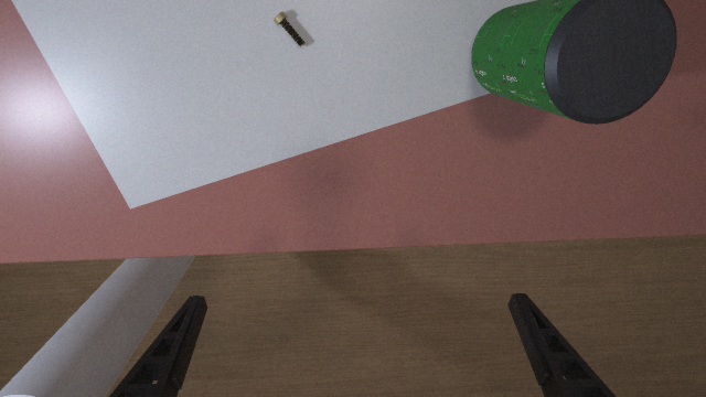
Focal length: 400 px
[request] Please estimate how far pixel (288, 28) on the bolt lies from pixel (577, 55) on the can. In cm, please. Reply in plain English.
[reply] About 18.9 centimetres, straight-line.
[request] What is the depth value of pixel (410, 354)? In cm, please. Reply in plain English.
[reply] Approximately 140.1 centimetres.
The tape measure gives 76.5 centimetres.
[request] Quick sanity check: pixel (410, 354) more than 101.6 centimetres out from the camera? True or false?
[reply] false
